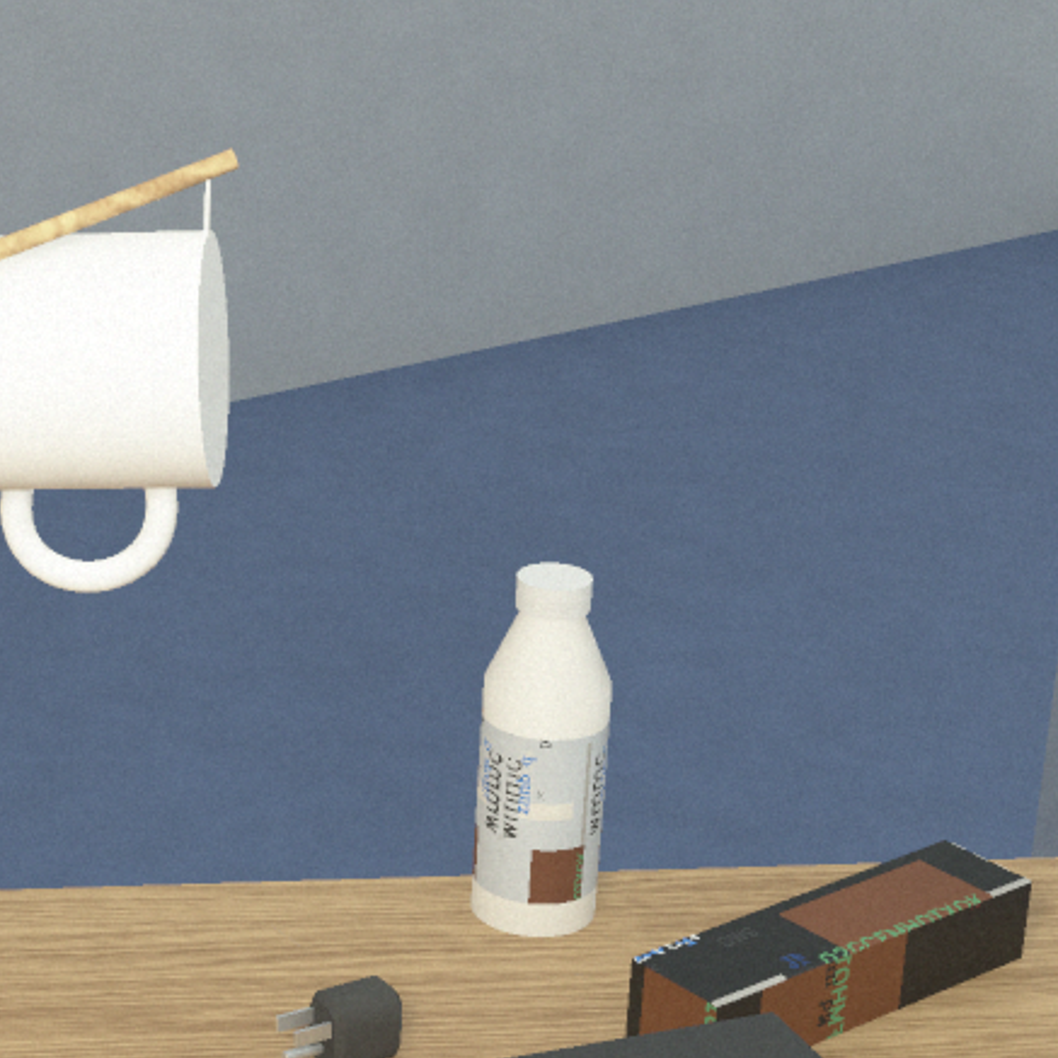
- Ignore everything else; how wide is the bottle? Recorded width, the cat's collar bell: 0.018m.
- In reality, the bottle is 0.05m wide.
